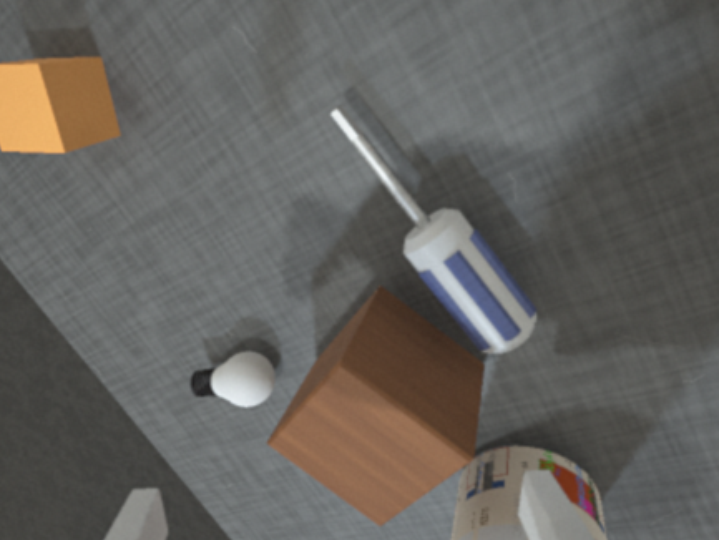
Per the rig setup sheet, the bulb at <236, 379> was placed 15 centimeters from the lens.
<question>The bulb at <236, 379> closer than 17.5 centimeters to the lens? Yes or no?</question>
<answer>Yes</answer>
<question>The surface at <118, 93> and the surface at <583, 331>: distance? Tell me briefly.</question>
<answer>Going straight from the surface at <118, 93> to the surface at <583, 331> covers 13.7 centimeters.</answer>
